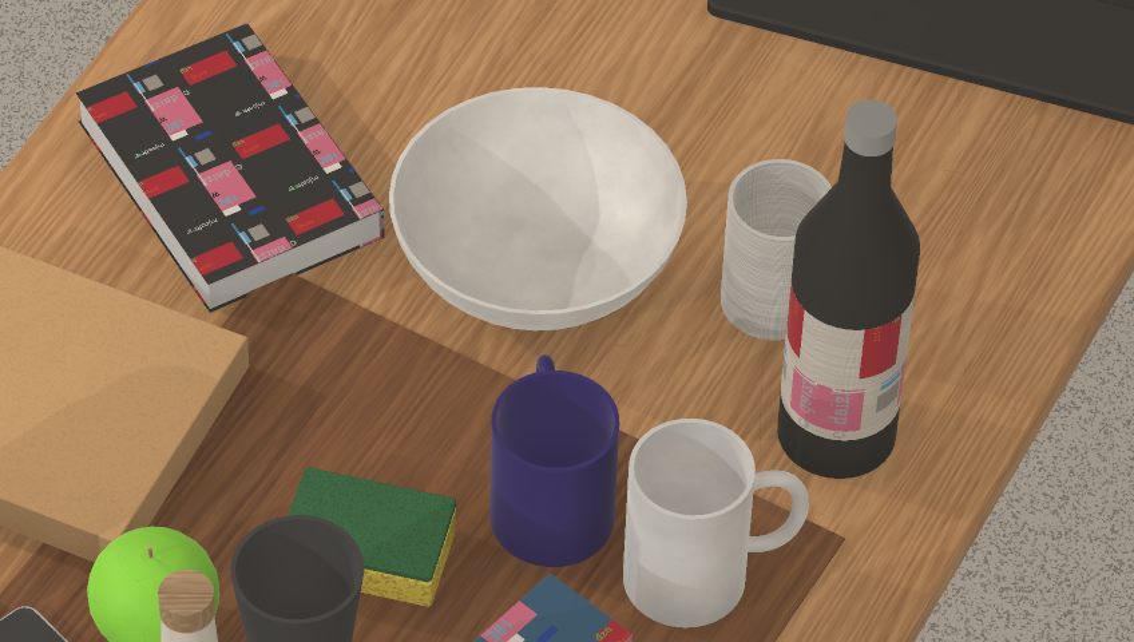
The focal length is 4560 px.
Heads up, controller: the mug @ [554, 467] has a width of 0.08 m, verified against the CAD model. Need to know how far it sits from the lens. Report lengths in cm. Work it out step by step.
Real size = 8.0 cm (your figure)
Edge pixels: (491, 460), (617, 460)
Apparent size = 617 - 491 = 126 px
Depth = focal length * real size / apparent size = 4560 * 8.0 / 126 = 289.5 cm
